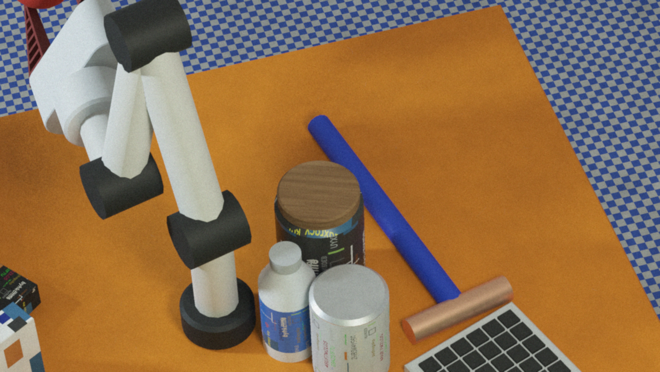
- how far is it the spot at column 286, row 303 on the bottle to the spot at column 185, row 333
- approximately 0.14 m
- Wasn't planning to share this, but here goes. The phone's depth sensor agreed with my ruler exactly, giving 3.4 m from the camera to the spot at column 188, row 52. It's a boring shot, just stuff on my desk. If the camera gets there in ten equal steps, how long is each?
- 0.34 m
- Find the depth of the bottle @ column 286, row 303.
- approximately 1.98 m
